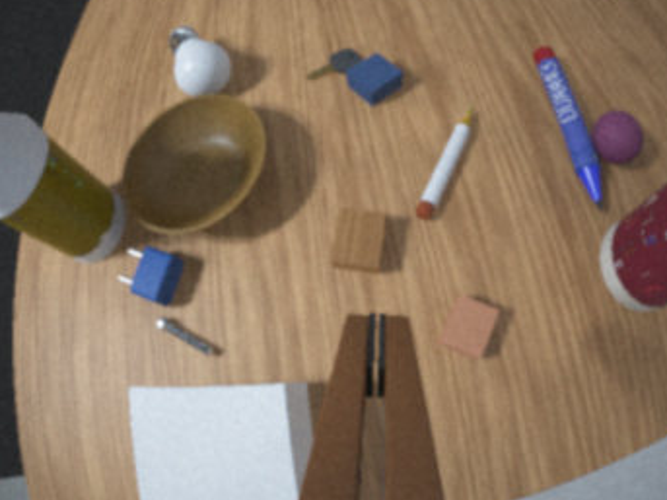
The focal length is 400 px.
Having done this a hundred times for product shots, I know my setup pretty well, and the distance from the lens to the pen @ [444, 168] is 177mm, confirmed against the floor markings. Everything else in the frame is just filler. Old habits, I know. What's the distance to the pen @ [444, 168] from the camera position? 177mm
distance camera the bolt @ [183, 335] 169mm
